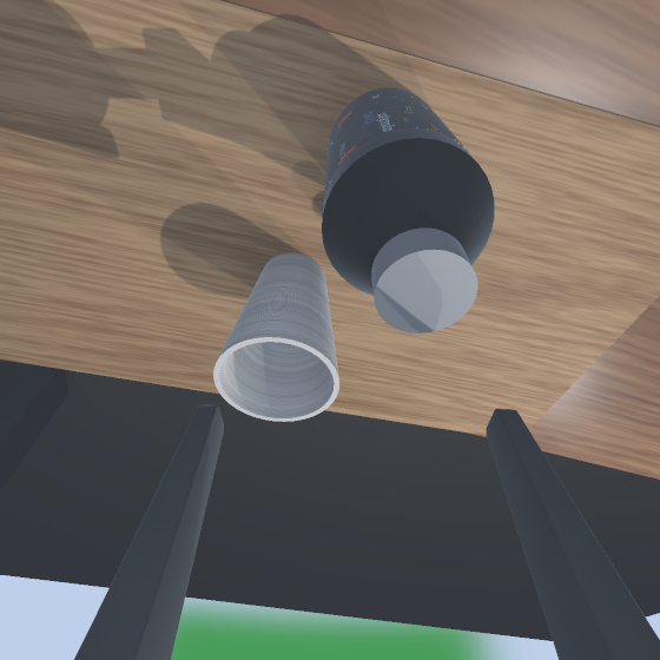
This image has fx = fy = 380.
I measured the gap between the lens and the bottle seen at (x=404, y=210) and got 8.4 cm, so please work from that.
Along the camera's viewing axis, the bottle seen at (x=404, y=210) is 8.4 cm out.
